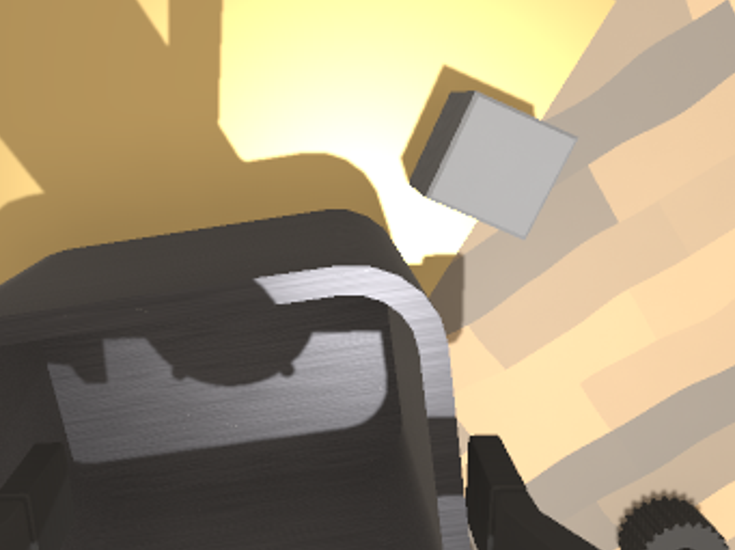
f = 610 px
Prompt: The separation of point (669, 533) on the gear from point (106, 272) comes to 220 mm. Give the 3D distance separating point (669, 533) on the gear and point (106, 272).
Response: 220 mm.

